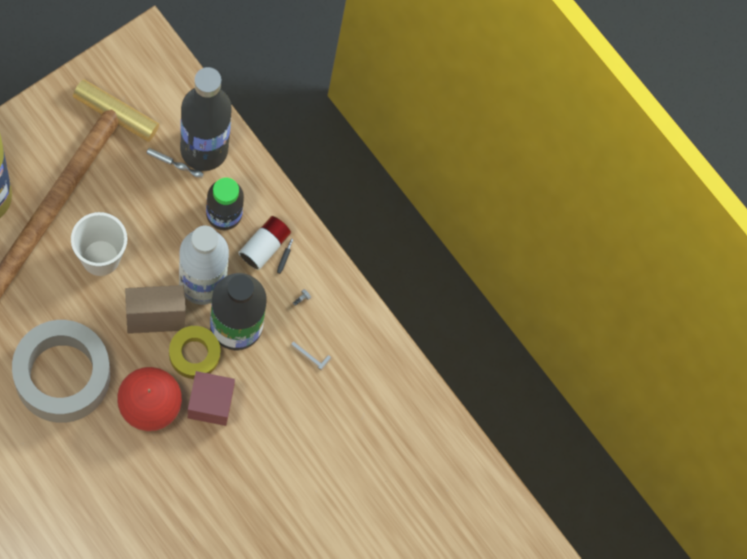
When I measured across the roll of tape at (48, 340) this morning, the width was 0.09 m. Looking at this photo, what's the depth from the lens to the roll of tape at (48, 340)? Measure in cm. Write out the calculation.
True size: about 9.0 cm (from the question)
Opposite edges: (12, 371), (109, 371)
Apparent size = 109 - 12 = 97 px
Focal length: about 2230 px
Distance = focal length * true size / apparent size = 2230 * 9.0 / 97 = 206.9 cm
